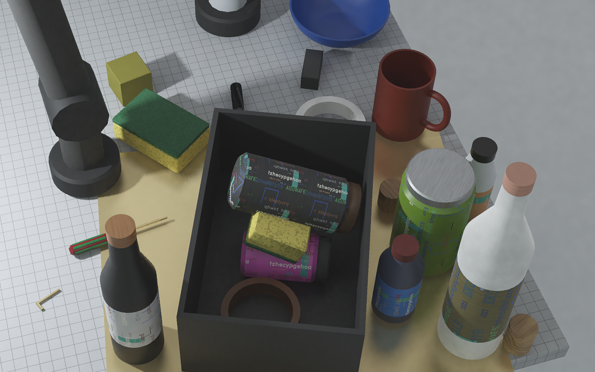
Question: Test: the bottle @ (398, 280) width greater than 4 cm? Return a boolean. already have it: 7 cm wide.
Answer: True

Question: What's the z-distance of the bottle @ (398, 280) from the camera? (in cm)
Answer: 160

